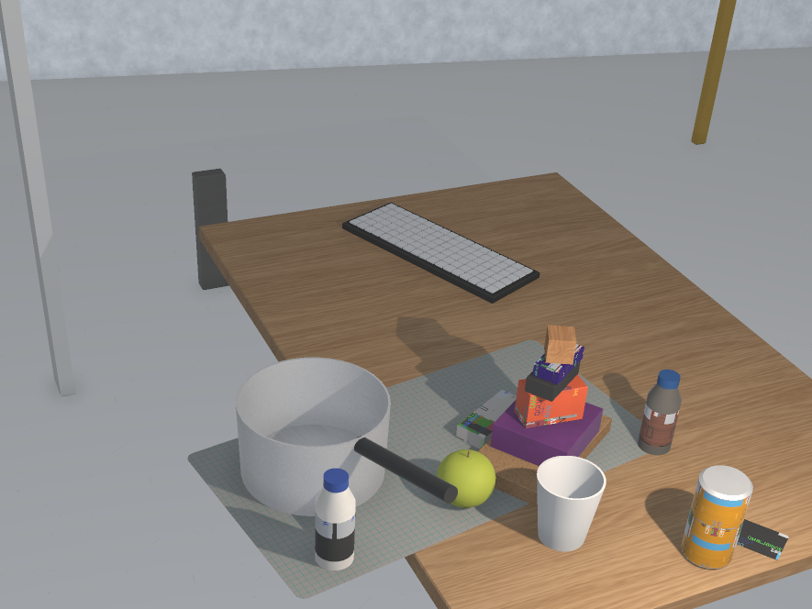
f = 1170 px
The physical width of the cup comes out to 0.07 metres.
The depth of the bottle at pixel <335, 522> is 1.38 metres.
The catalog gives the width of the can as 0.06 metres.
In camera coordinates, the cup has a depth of 1.33 metres.
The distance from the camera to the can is 1.32 metres.
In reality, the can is 0.06 metres wide.
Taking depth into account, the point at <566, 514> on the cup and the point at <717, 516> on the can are 0.17 metres apart.
